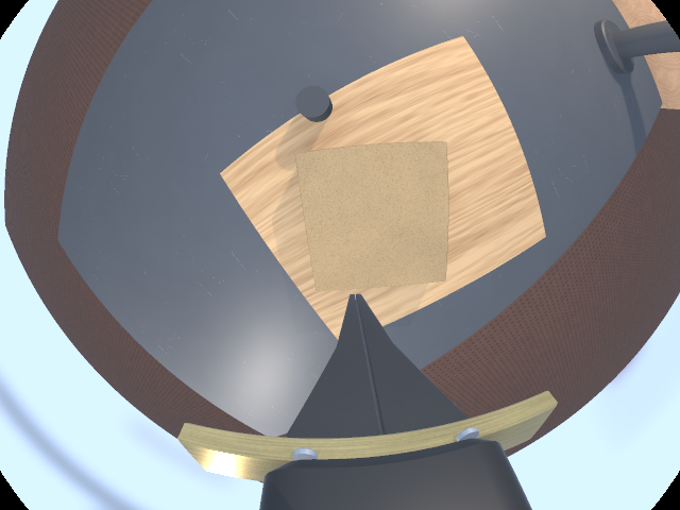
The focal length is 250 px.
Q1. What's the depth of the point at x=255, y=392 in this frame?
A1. 35.9 cm

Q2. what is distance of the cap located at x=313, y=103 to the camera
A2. 17.9 cm

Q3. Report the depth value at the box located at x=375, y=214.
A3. 20.3 cm

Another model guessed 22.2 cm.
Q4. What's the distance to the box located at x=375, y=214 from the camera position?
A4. 20.3 cm

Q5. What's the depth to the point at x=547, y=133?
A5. 18.7 cm

